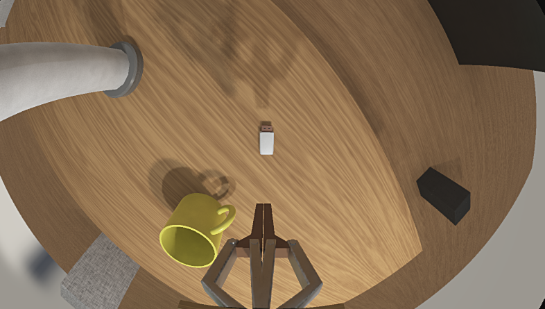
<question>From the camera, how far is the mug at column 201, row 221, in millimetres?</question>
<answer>I'd say 237 millimeters.</answer>
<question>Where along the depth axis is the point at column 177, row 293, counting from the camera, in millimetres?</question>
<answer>1471 millimeters, roughly.</answer>
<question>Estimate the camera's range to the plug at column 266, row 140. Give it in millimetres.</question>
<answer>Approximately 262 millimeters.</answer>
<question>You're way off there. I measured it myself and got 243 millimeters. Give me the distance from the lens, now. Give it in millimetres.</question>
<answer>The depth is 243 millimeters.</answer>
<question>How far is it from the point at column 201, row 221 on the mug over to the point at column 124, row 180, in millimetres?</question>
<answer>It comes to 175 millimeters.</answer>
